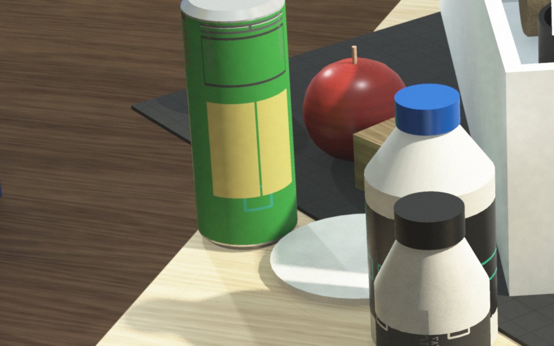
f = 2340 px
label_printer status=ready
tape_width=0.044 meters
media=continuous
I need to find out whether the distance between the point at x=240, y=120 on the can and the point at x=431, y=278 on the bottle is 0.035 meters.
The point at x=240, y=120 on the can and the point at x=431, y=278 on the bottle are 0.233 meters apart.
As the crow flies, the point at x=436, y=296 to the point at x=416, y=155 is 0.106 meters.
